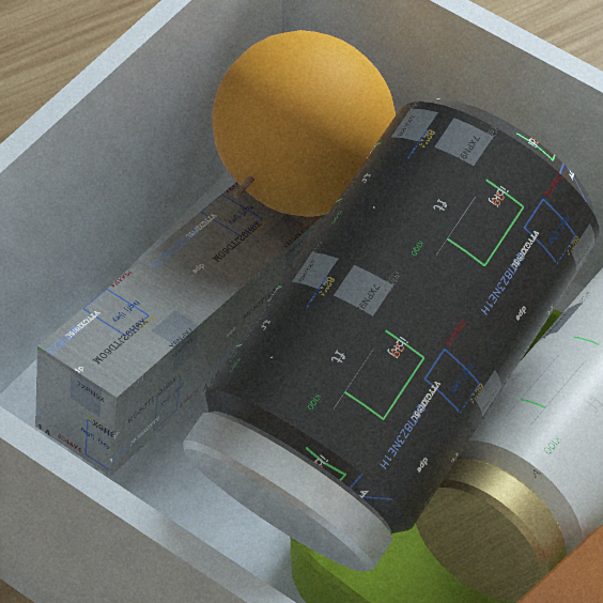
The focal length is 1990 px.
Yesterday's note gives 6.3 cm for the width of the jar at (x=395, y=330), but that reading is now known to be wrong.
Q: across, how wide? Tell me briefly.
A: 8 cm, roughly.
